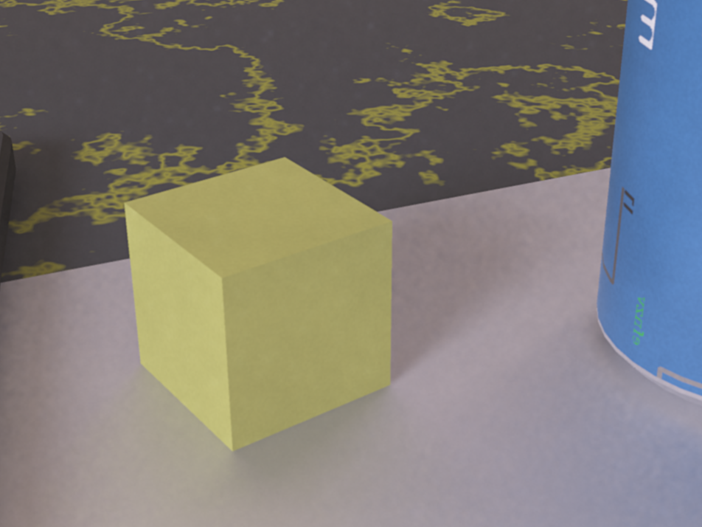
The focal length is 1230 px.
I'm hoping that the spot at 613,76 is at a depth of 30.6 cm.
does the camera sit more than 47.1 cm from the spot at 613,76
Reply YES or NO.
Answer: NO
